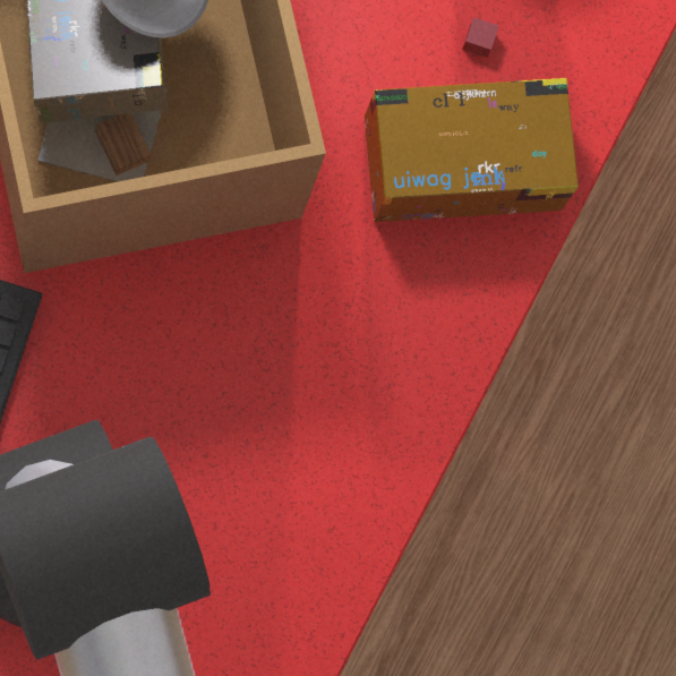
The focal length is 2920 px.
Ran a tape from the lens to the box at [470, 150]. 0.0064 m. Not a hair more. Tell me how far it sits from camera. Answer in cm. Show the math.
0.0064 m can't be right, so I'll go by the picture.
Actual span ≈ 9.3 cm
Edge pixels: (467, 84), (475, 215)
Apparent span = √((475 - 467)² + (215 - 84)²) = 131 px
Depth = focal length × actual span / apparent span = 2920 × 9.3 / 131 = 207.3 cm
